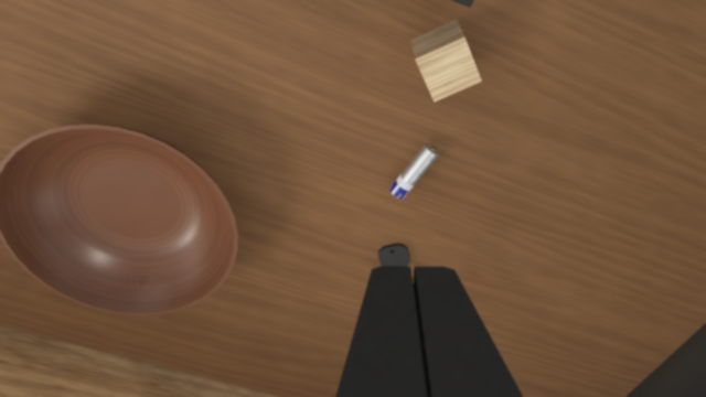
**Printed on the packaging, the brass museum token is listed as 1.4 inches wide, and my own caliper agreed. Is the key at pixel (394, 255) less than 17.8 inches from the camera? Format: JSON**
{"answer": false}

